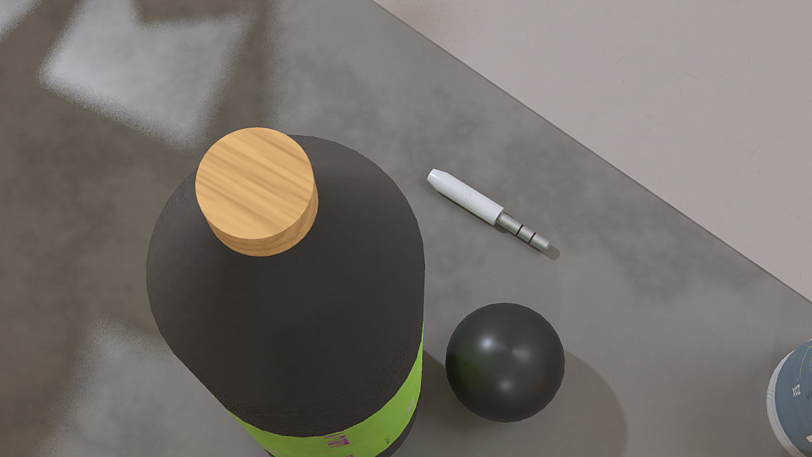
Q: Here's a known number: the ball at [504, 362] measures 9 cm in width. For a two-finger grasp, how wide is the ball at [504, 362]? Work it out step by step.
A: True span = 9.0 cm (from the question)
No estimate is needed, so the answer is 9.0 cm.
